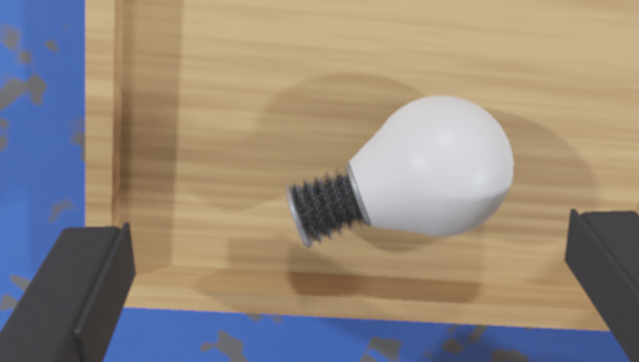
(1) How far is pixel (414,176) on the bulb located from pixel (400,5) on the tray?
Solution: approximately 0.037 m
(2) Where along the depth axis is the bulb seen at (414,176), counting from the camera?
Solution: approximately 0.135 m
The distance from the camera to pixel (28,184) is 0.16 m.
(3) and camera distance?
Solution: 0.16 m
